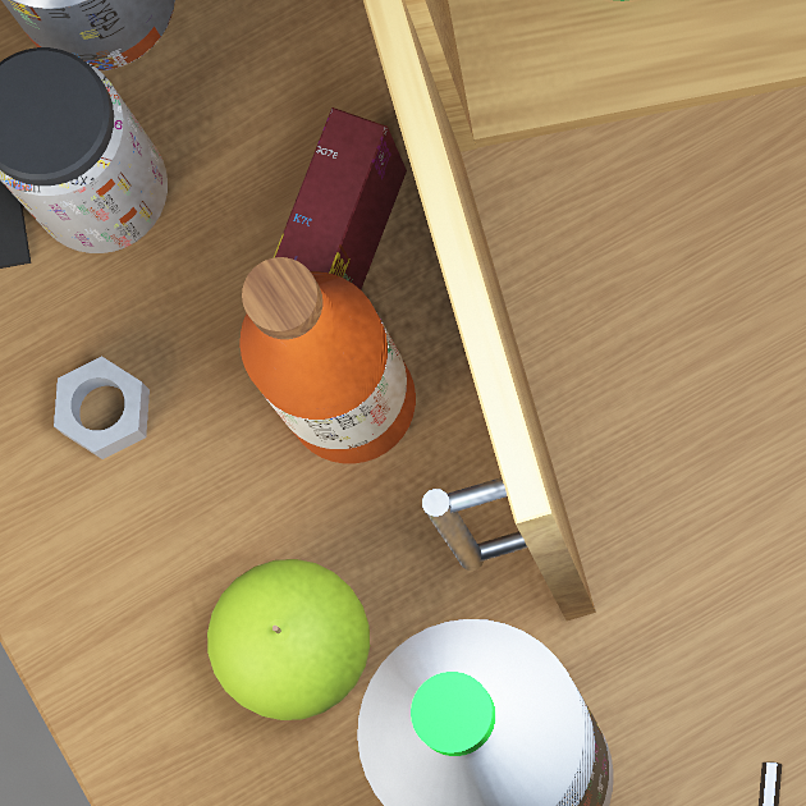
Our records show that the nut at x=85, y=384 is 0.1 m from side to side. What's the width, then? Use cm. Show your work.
True size ≈ 10.0 cm (as stated)
No estimate is needed, so the answer is 10.0 cm.
